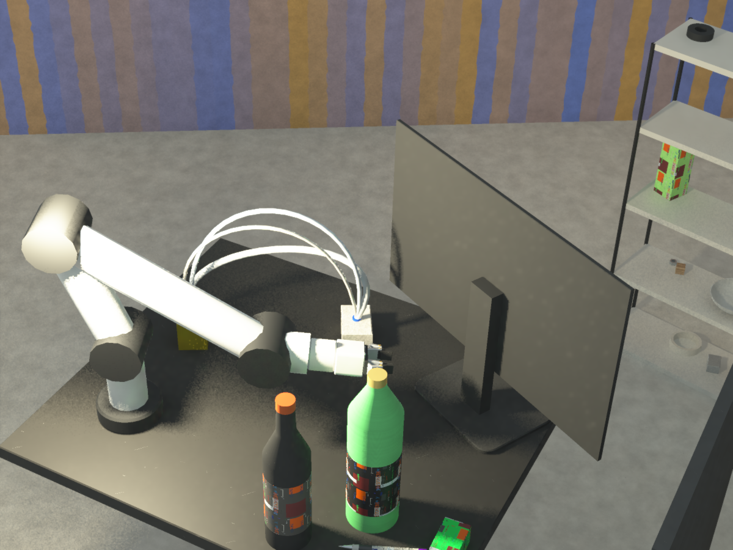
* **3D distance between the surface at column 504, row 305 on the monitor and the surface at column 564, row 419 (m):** 0.2
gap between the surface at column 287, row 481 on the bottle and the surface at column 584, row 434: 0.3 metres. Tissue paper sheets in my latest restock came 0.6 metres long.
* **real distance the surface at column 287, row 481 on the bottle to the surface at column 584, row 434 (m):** 0.3
